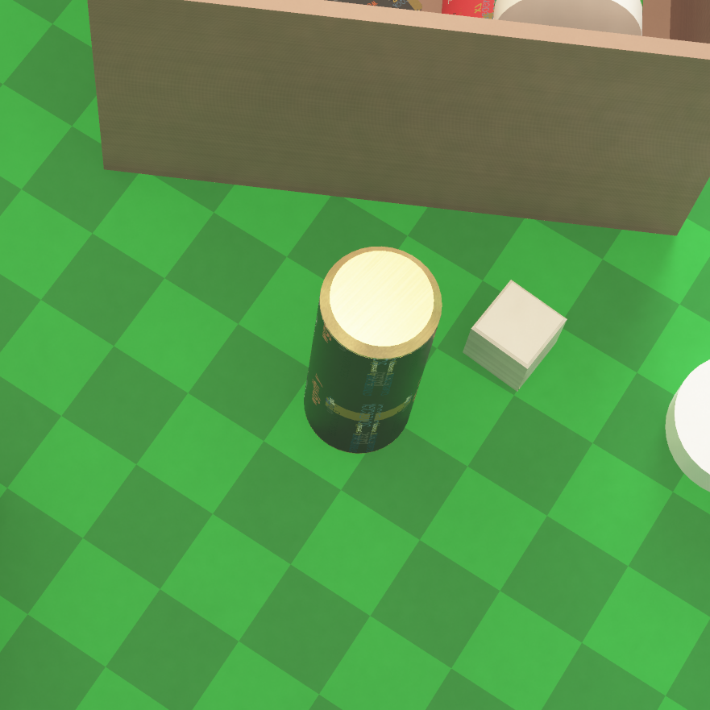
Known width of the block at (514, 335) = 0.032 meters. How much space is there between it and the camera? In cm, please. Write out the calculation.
True size ≈ 3.2 cm (as stated)
Opposite edges: (484, 313), (544, 357)
Size in pixels = √((544 − 484)² + (357 − 313)²) = 74 px
Focal length ≈ 1850 px
Distance = focal length × true size / size in pixels = 1850 × 3.2 / 74 = 80.0 cm
